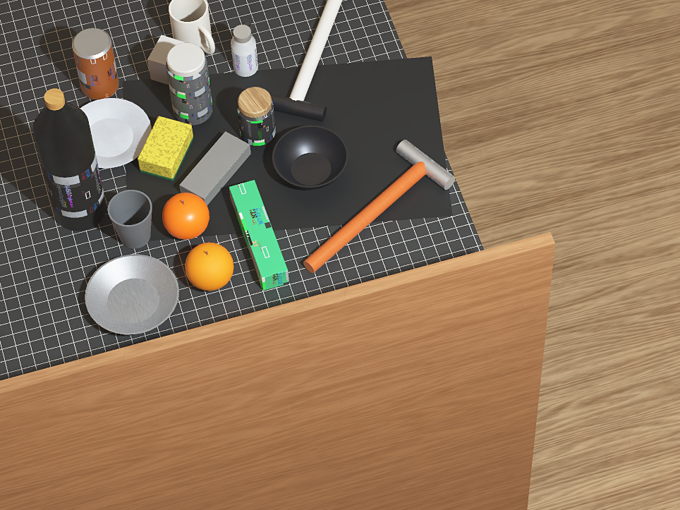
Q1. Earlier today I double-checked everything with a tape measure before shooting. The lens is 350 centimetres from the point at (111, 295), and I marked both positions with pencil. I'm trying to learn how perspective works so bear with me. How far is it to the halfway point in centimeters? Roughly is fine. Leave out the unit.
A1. 175

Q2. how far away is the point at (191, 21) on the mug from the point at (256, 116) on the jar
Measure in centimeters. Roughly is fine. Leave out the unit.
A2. 30

